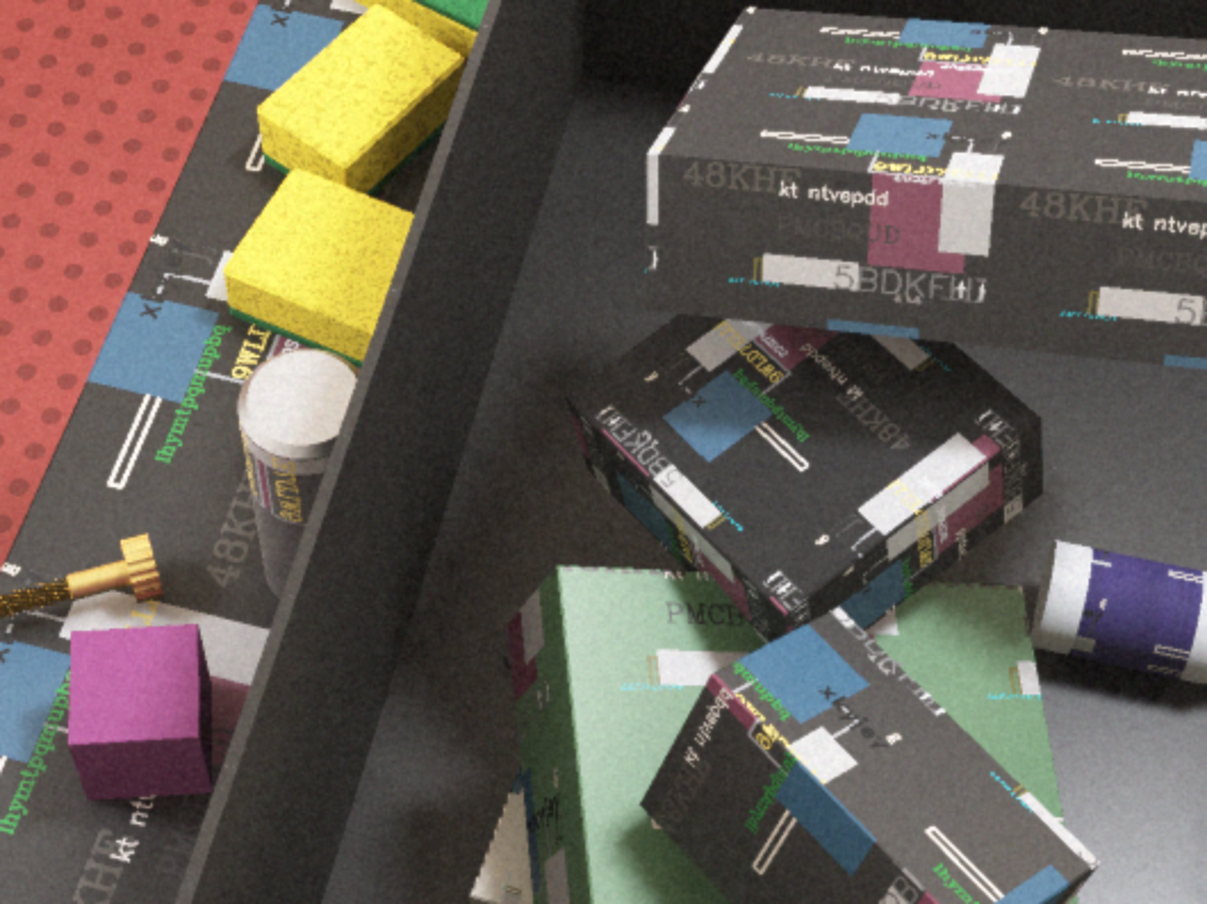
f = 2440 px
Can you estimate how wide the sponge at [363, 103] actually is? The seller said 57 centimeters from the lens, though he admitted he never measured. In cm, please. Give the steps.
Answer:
Depth ~ 117.9 cm
Opposite edges: (299, 167), (436, 40)
Apparent span = sqrt((436 - 299)**2 + (167 - 40)**2) = 187 px
Actual span = depth * apparent span / focal length = 117.9 * 187 / 2440 = 9.0 cm
